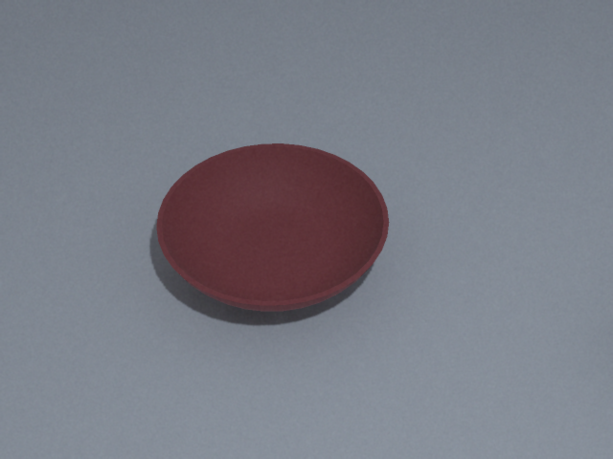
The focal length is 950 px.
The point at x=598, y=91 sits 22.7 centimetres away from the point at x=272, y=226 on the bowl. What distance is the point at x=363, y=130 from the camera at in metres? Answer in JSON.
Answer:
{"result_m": 0.55}
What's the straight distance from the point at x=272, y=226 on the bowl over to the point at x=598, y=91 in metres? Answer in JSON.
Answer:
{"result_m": 0.227}
